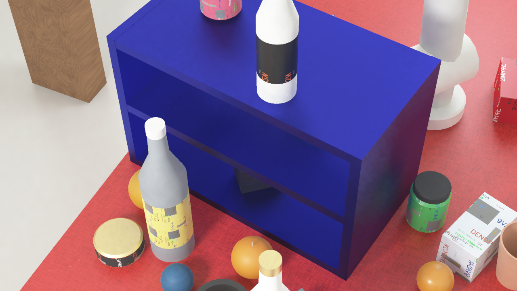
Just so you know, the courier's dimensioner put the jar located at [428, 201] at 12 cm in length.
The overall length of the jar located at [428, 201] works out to 12 cm.
